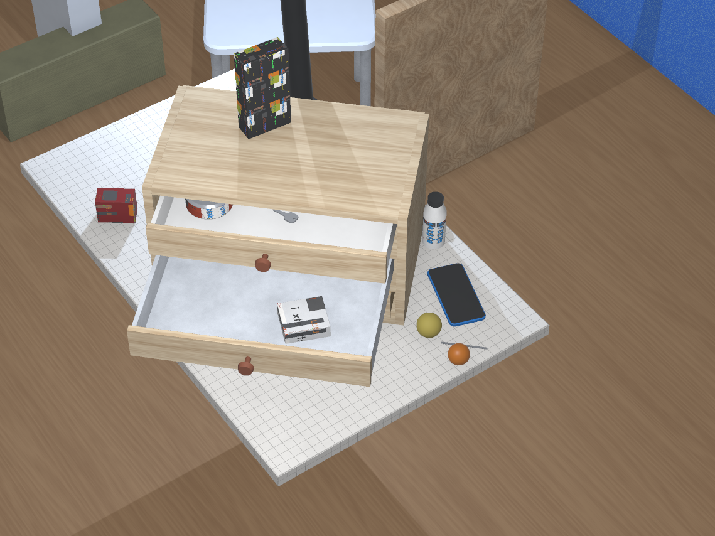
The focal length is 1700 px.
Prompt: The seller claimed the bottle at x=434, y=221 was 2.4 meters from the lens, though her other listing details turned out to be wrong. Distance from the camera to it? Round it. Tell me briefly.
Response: About 3.2 meters from the camera.

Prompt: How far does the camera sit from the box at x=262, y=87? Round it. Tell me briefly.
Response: The depth is 3 meters.

